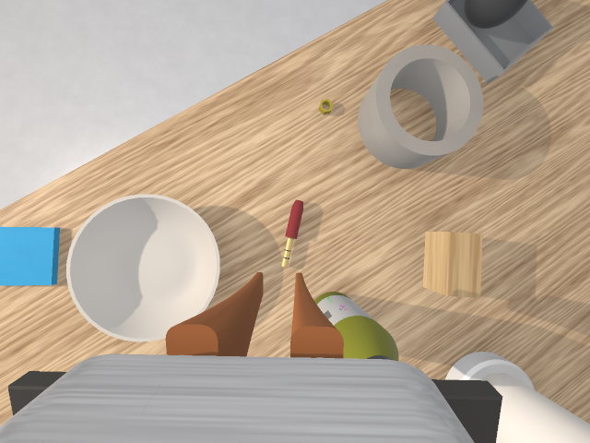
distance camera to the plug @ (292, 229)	24.7 cm
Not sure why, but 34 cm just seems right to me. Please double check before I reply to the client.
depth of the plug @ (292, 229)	24.7 cm
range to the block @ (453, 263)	23.2 cm
